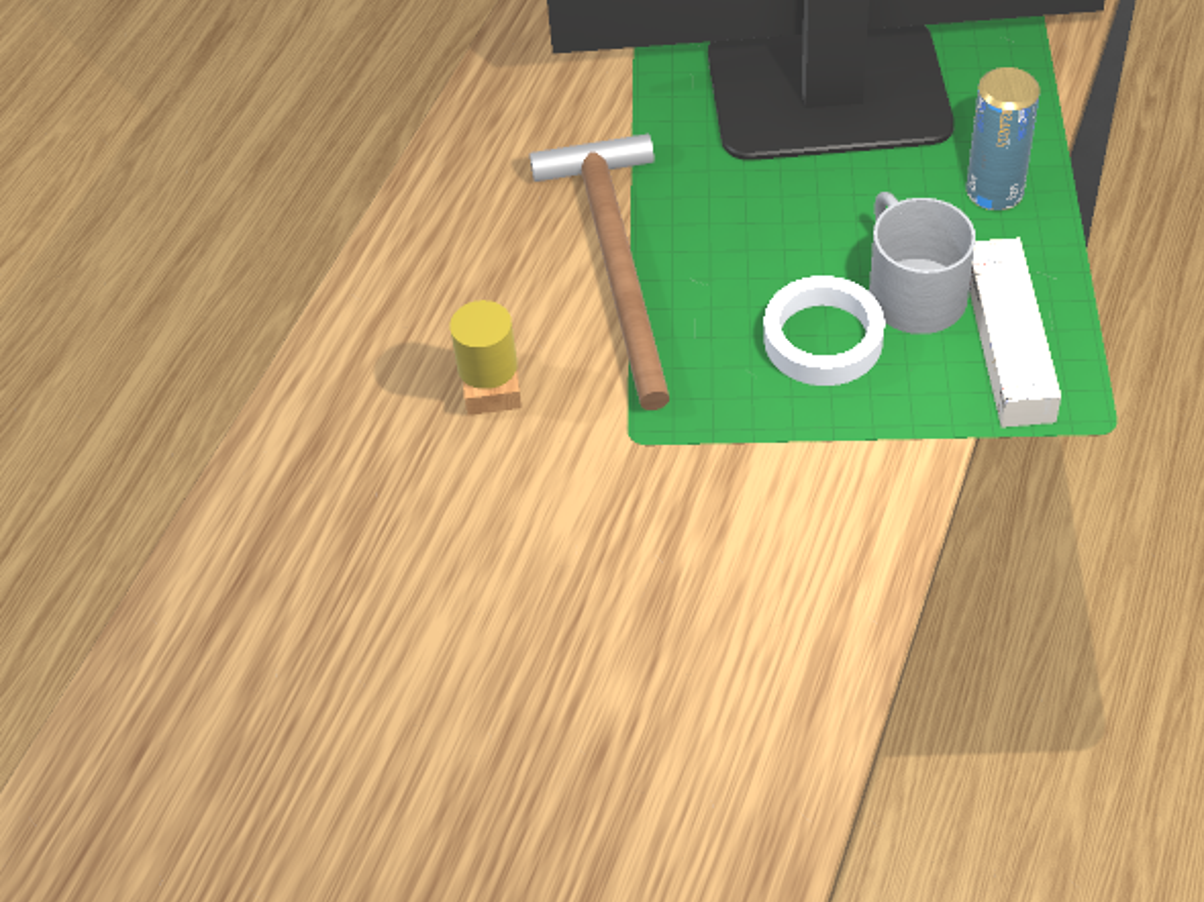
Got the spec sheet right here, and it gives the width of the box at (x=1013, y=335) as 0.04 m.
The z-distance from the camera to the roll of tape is 1.25 m.
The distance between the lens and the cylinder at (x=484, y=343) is 1.2 m.
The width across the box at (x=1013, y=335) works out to 0.04 m.
